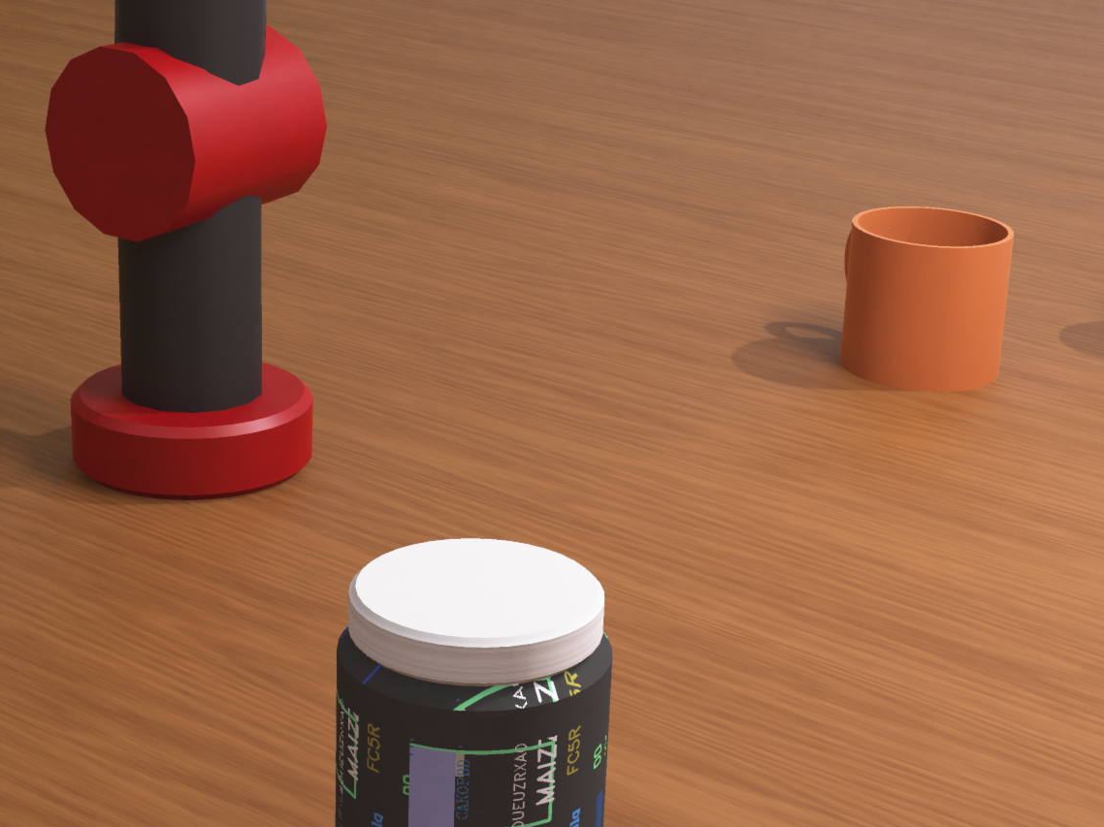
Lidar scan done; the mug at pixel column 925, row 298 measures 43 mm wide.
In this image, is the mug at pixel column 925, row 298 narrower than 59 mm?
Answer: Yes.
